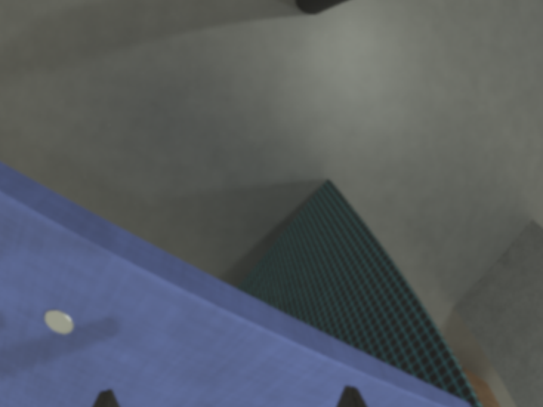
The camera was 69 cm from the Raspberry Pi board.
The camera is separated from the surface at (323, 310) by 73 cm.
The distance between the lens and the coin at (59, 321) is 17 cm.
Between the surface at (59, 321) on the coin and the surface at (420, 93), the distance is 111 cm.
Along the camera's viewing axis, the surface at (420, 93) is 98 cm out.
